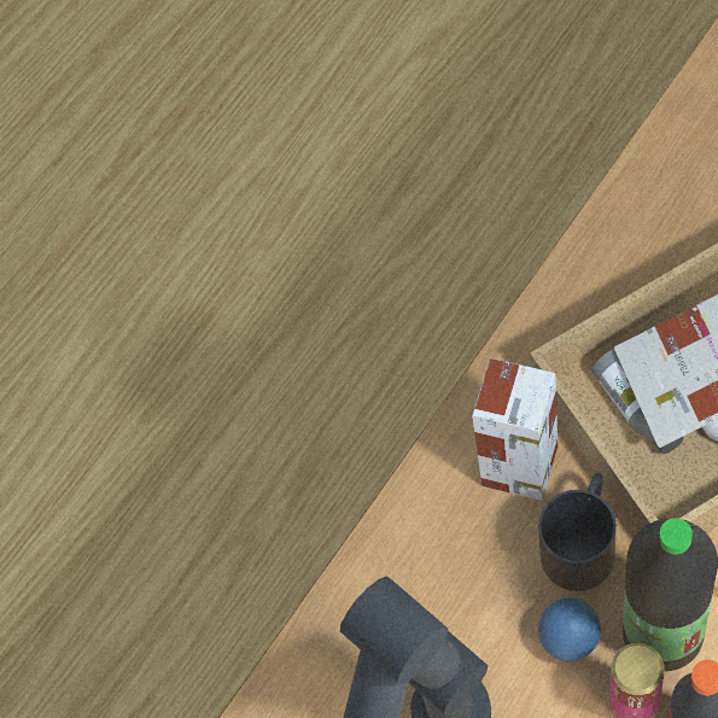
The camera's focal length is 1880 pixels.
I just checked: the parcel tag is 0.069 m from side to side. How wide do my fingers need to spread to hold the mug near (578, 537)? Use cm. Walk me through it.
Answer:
Distance from the camera ≈ 204.6 cm
Edge pixels: (540, 535), (615, 530)
Size in the image = √((615 − 540)² + (535 − 530)²) = 75 px
Physical size = distance from the camera × size in the image / focal length = 204.6 × 75 / 1880 = 8.2 cm
